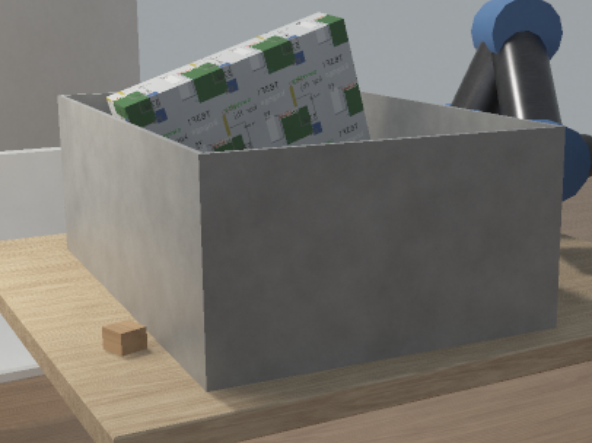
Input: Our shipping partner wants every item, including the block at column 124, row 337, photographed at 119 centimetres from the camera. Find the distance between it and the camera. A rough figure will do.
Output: 102 centimetres
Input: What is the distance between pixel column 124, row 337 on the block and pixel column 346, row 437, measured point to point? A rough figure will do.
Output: 188 centimetres
